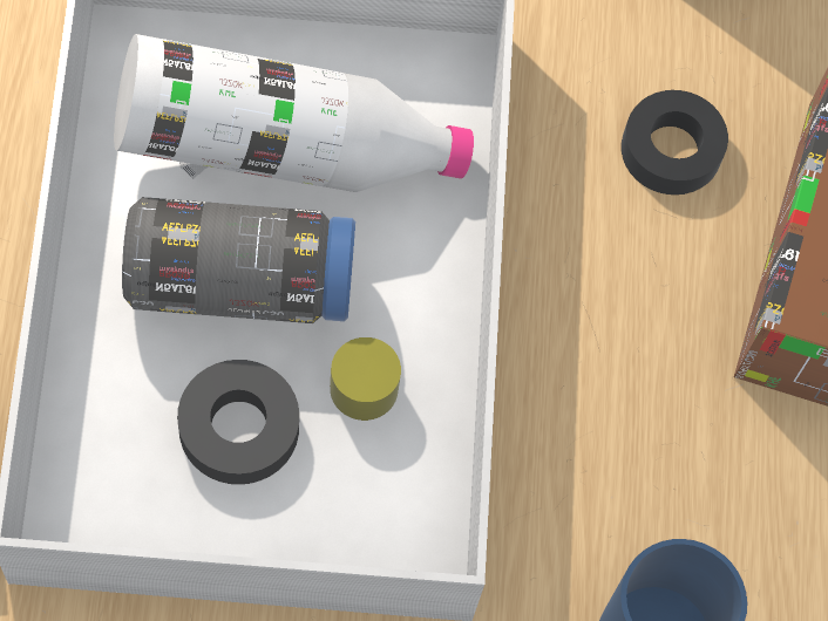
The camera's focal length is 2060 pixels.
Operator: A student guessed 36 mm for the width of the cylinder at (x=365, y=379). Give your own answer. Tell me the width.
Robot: The true width of the cylinder at (x=365, y=379) is 38 mm.
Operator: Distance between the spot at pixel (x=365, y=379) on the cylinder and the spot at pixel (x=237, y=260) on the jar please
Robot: The Euclidean distance from the spot at pixel (x=365, y=379) on the cylinder to the spot at pixel (x=237, y=260) on the jar measures 98 mm.
